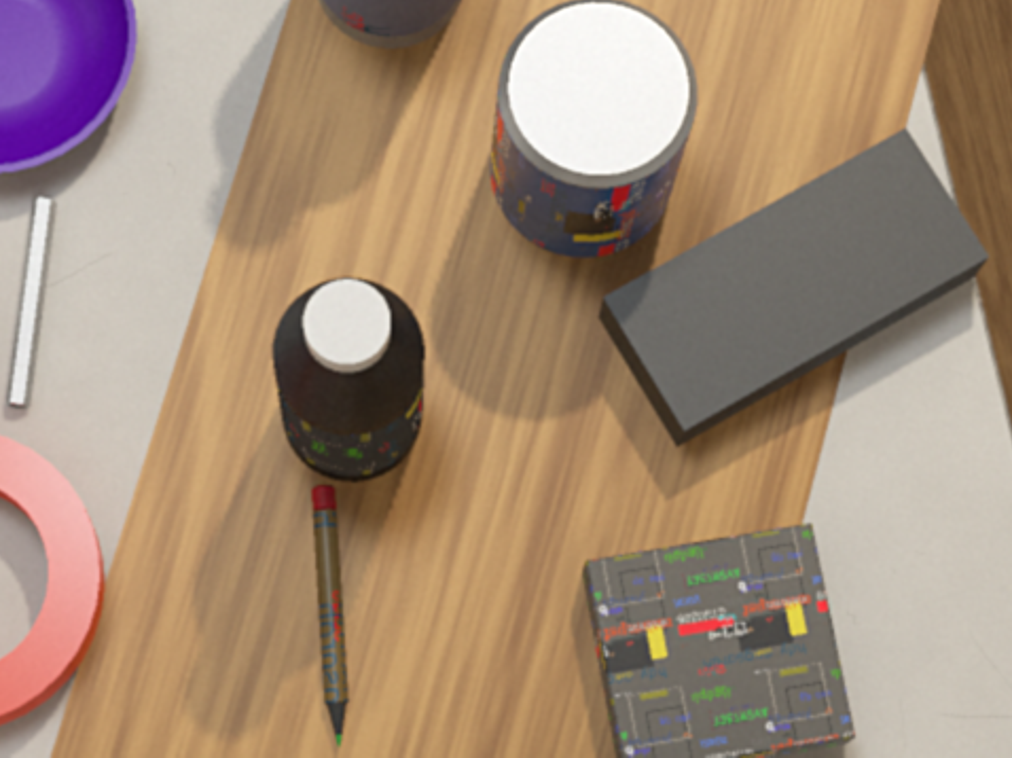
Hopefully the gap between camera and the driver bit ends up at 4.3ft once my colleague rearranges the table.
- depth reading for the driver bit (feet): 4.1
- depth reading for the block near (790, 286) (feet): 4.1
